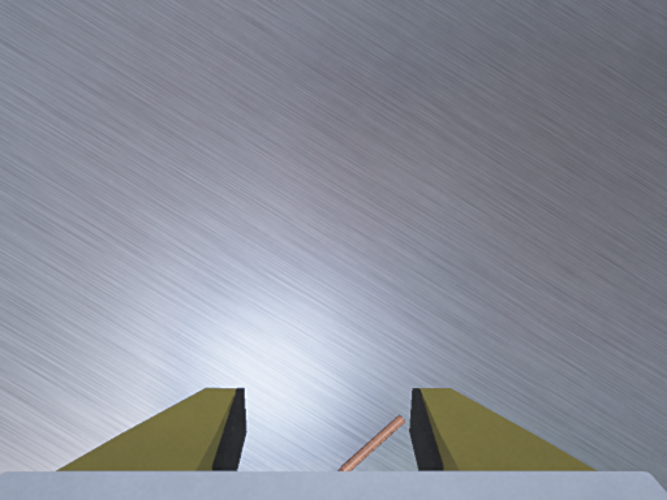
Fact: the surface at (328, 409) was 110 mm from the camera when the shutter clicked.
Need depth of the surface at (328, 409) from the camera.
110 mm
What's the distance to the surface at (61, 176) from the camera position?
112 mm
